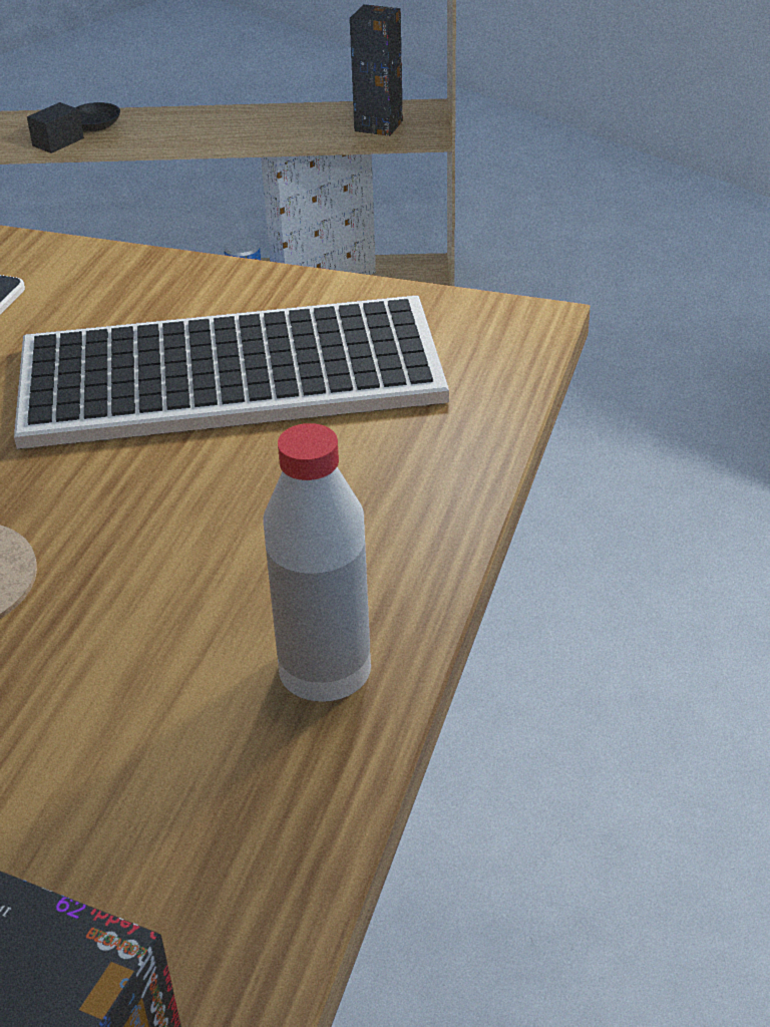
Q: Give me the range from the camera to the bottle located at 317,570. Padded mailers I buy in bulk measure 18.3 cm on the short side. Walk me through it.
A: Real size ≈ 5.1 cm
Opposite edges: (267, 565), (365, 559)
Apparent size = √((365 − 267)² + (565 − 559)²) = 98 px
Focal length ≈ 1420 px
Depth = focal length × real size / apparent size = 1420 × 5.1 / 98 = 73.9 cm
